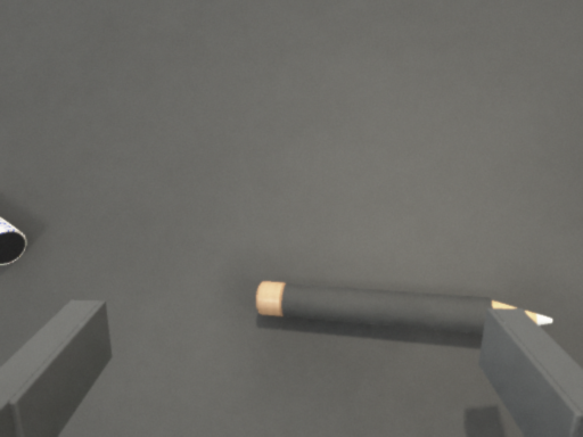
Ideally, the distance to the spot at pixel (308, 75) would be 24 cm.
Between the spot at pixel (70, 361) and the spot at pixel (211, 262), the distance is 9.3 cm.
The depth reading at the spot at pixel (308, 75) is 25 cm.
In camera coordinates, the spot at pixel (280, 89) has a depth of 24.8 cm.
